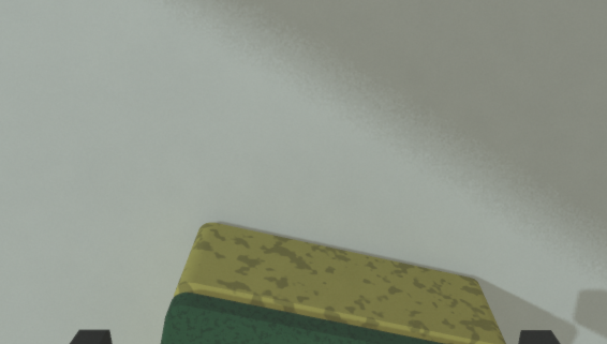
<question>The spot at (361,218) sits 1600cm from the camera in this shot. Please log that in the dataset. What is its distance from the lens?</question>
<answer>It looks closer to 13cm, so I'd double-check that 1600cm.</answer>
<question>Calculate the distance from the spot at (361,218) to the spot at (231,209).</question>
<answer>3cm</answer>
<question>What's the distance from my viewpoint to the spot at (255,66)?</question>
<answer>12cm</answer>
